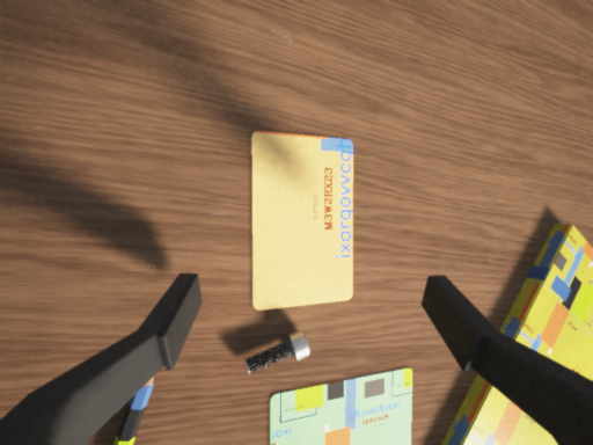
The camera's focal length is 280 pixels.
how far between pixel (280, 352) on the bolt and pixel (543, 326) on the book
about 7.2 inches
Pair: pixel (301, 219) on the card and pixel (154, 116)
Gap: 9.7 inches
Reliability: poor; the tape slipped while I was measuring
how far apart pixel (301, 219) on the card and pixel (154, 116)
about 3.1 inches
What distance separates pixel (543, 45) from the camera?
about 7.7 inches
